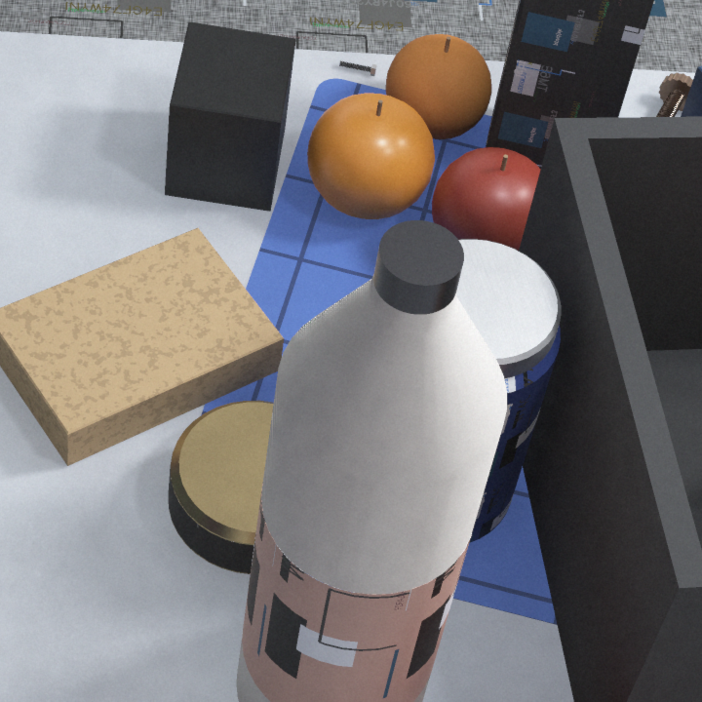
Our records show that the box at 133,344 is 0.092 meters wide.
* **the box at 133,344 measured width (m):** 0.092
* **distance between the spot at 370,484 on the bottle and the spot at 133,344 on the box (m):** 0.317
